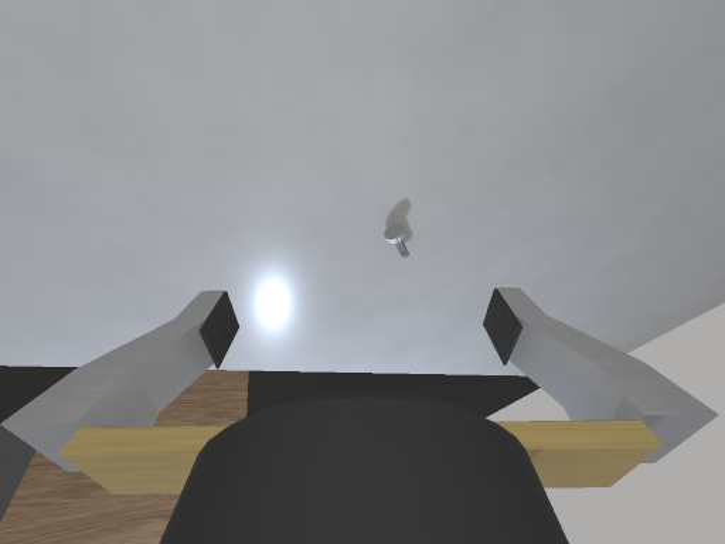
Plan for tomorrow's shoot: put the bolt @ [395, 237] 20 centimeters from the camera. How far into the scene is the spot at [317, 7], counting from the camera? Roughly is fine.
approx. 11 centimeters
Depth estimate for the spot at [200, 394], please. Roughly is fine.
approx. 117 centimeters
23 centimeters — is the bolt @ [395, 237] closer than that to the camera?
yes
